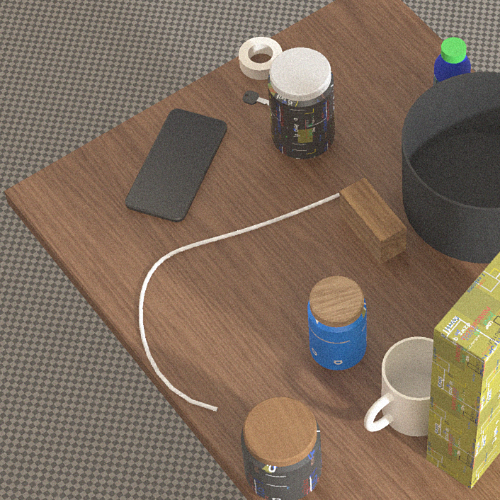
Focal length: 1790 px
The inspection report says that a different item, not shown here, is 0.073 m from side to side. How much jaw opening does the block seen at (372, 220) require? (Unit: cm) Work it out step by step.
Depth ≈ 209.8 cm
Opposite edges: (356, 233), (389, 207)
Size in pixels = √((389 − 356)² + (233 − 207)²) = 42 px
Actual size = depth × size in pixels ÷ focal length = 209.8 × 42 ÷ 1790 = 4.9 cm
